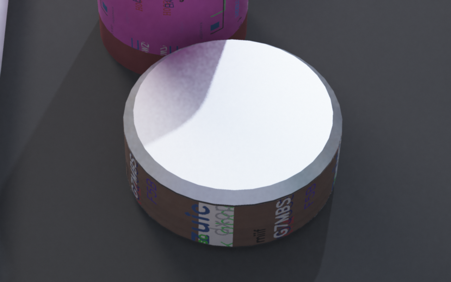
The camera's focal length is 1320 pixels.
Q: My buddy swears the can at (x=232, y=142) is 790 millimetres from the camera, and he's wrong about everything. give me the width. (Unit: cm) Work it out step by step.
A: Distance ≈ 50.4 cm
Edge pixels: (125, 149), (341, 137)
Size in the image = √((341 − 125)² + (149 − 137)²) = 216 px
Physical size = distance × size in the image / focal length = 50.4 × 216 / 1320 = 8.2 cm
